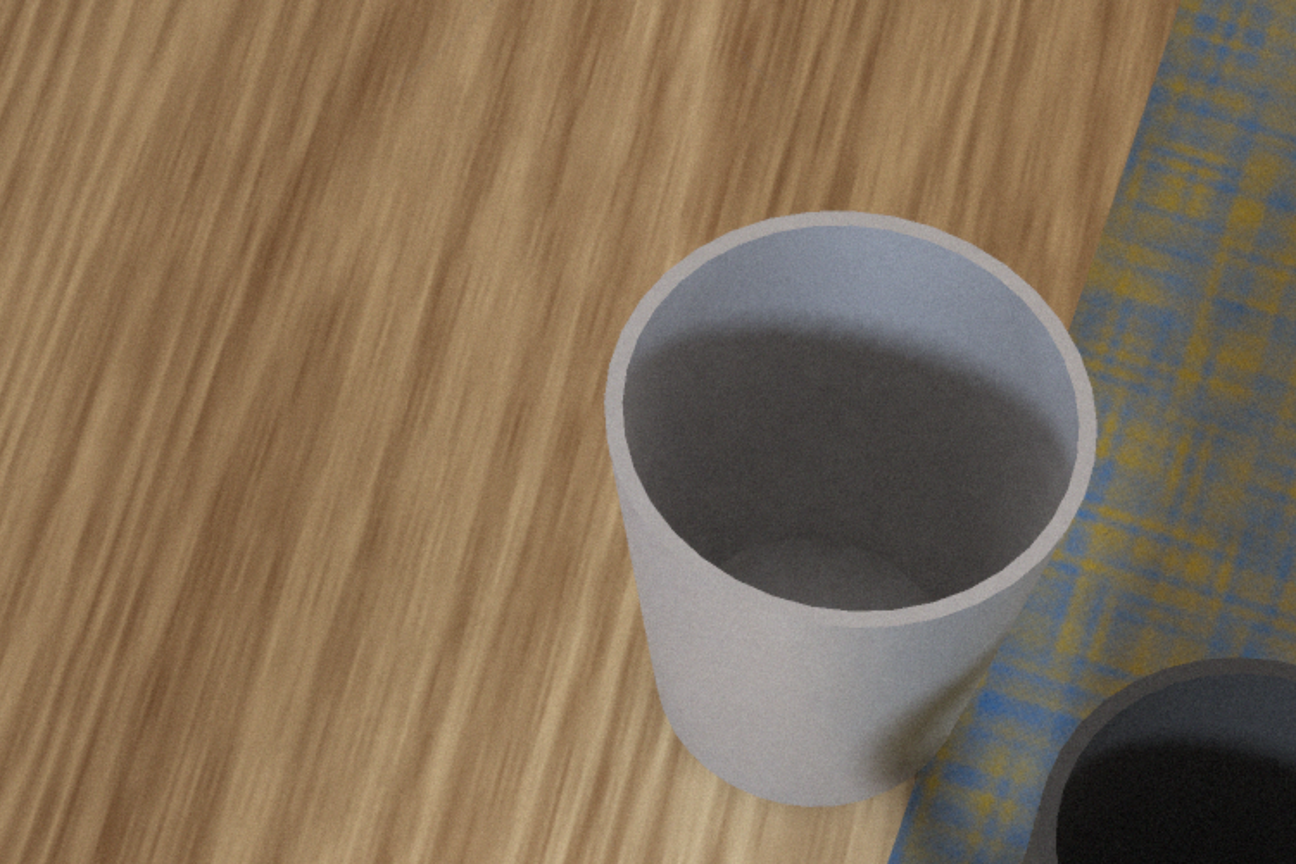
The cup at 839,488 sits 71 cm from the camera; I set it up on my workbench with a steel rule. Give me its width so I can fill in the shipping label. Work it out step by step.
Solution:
Distance: about 71.0 cm, as given
Endpoints: (628, 547), (1094, 454)
Apparent span = sqrt((1094 - 628)^2 + (547 - 454)^2) = 475 px
Focal length: about 3990 px
Actual span = distance * apparent span / focal length = 71.0 * 475 / 3990 = 8.5 cm
